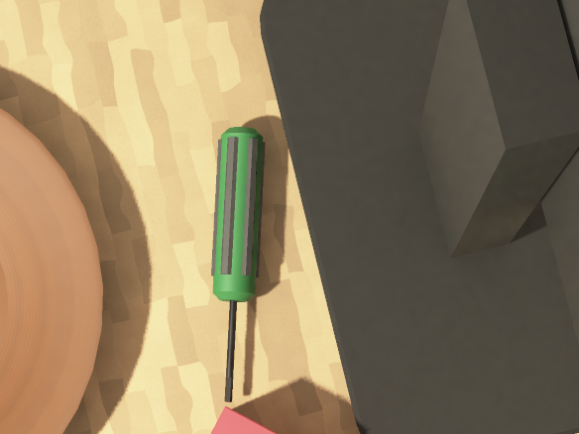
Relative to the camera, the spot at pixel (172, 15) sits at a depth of 845 millimetres.
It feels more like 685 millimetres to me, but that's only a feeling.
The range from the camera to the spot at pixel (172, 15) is 845 millimetres.
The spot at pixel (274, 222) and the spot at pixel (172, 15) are 100 millimetres apart.
